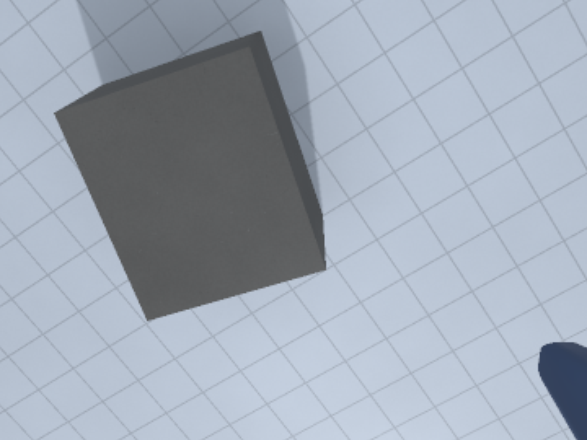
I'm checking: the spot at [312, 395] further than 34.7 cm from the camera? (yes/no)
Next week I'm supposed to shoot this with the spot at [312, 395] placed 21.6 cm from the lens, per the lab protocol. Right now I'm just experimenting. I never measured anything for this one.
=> No.
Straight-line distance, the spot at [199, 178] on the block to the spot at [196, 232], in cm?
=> 1.6 cm.
